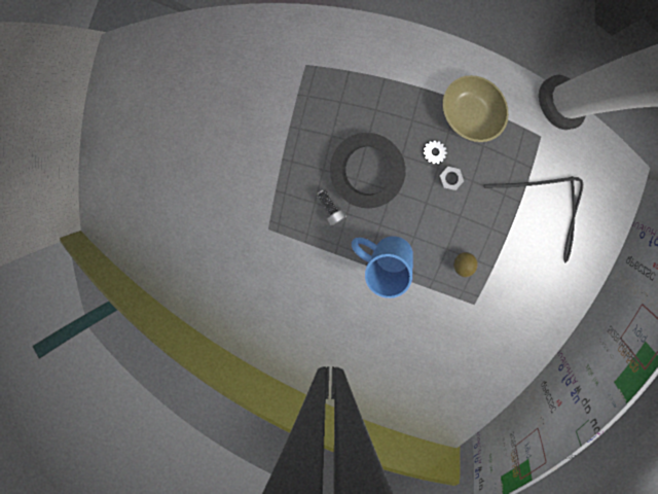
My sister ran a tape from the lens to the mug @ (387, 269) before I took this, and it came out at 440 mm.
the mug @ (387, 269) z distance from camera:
440 mm
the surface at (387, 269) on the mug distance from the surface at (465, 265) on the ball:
132 mm
